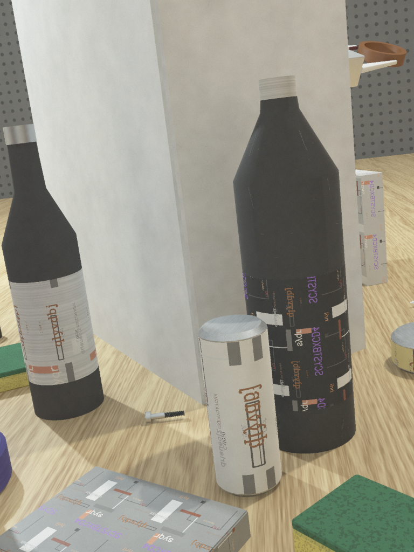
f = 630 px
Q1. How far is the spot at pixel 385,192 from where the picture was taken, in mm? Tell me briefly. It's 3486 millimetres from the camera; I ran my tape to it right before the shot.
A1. The depth of the spot at pixel 385,192 is 3486 millimetres.

